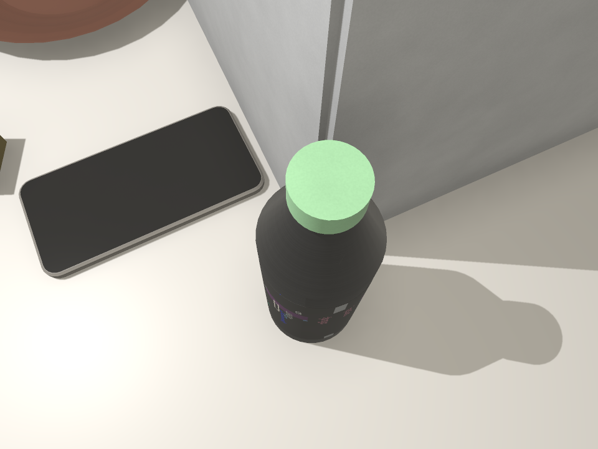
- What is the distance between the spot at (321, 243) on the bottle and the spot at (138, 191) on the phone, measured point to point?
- 20.9 cm
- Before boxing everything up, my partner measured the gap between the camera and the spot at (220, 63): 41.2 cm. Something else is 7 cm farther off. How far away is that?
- That would be 48.2 cm.
